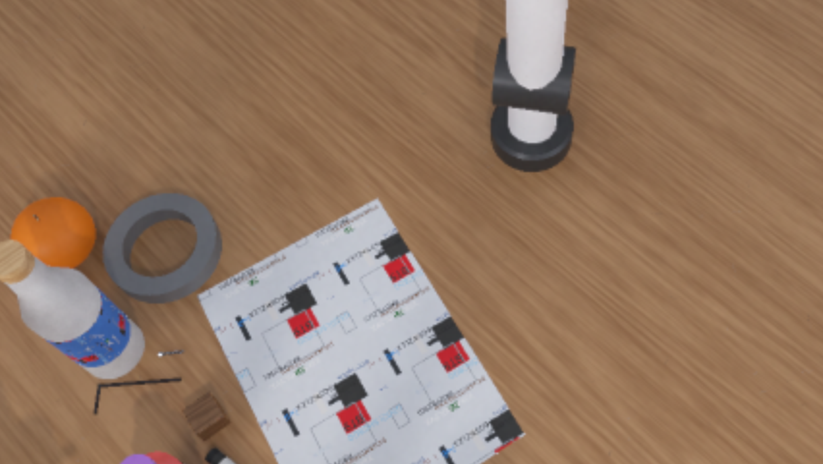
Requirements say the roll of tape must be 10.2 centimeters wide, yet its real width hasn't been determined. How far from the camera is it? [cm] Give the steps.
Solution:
Actual size ≈ 11.3 cm
Endpoints: (122, 289), (204, 207)
Size in pixels = √((204 - 122)² + (289 - 207)²) = 116 px
Focal length ≈ 920 px
Distance = focal length × actual size / size in pixels = 920 × 11.3 / 116 = 89.6 cm
